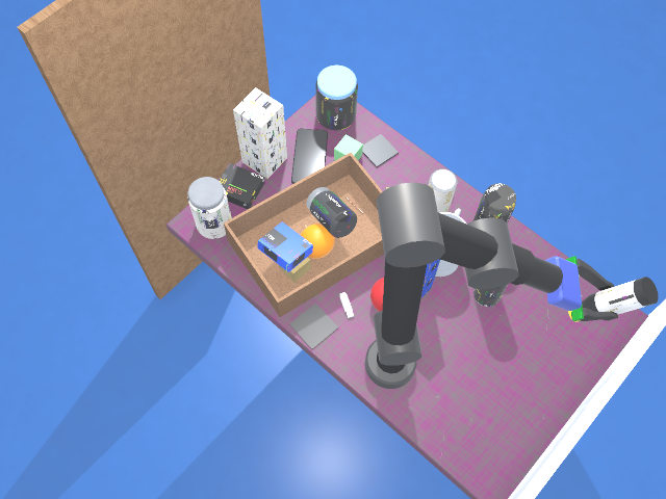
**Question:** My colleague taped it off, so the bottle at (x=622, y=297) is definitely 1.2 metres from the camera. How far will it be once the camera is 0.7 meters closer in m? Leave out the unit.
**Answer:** 0.5

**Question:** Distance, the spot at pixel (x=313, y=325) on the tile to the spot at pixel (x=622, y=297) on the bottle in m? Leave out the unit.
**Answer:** 0.569

